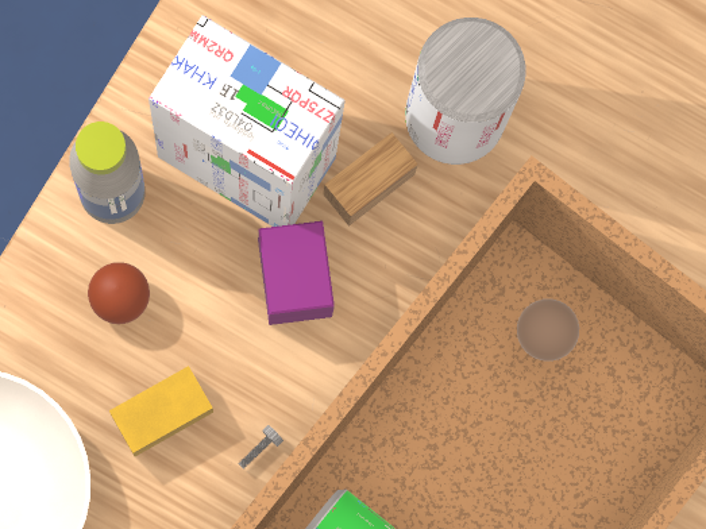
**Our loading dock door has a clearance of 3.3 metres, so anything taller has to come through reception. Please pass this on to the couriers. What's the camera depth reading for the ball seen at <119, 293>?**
1.48 metres.

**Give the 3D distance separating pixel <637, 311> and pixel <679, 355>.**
0.04 metres.

